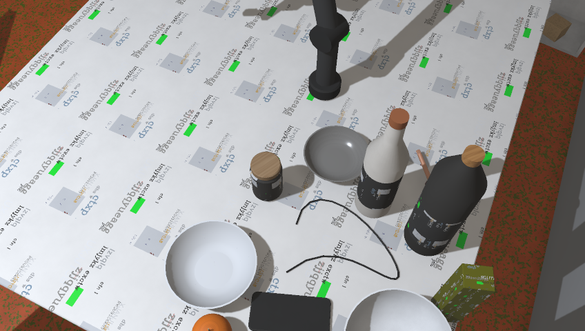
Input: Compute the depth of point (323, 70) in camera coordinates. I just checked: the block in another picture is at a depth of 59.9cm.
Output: 110.5cm.
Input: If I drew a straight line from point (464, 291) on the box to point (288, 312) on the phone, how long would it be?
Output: 32cm.
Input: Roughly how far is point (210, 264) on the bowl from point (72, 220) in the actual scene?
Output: 30.4cm.
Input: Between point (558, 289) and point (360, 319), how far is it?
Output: 83.4cm.
